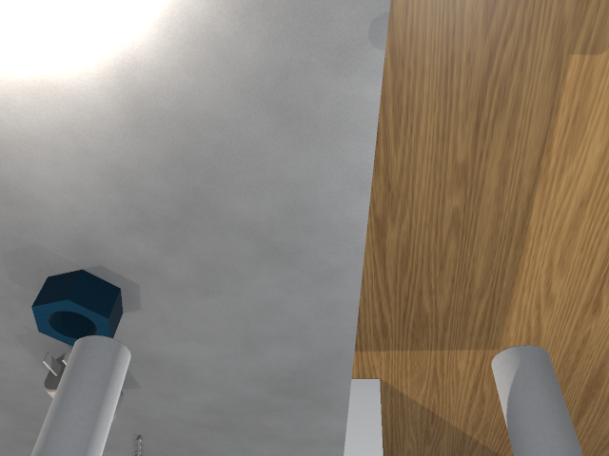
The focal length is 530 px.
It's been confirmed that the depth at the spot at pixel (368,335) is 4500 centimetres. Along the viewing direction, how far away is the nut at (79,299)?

27 centimetres

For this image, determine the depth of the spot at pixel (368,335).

About 180.9 centimetres, going by the photo. Is 4500 centimetres a typo?

